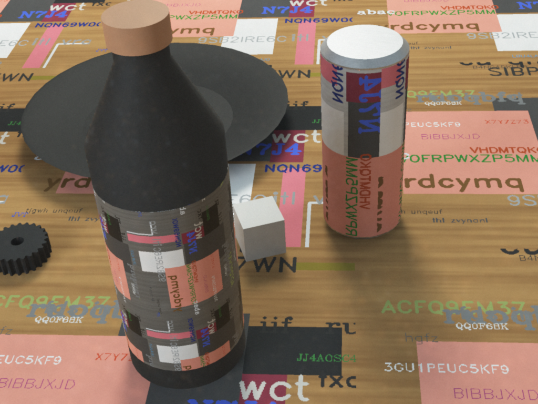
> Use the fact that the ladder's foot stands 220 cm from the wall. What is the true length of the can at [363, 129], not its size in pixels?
13.9 cm.
